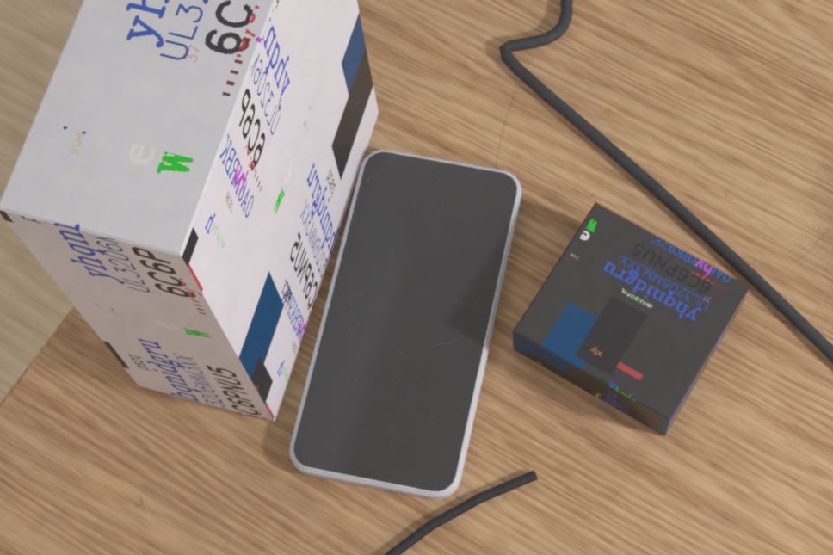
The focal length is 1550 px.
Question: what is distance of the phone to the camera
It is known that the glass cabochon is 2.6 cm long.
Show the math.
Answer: True size ≈ 15.4 cm
Edges: (370, 486), (440, 159)
Size in pixels = √((440 − 370)² + (486 − 159)²) = 334 px
Depth = focal length × true size ÷ size in pixels = 1550 × 15.4 ÷ 334 = 71.5 cm
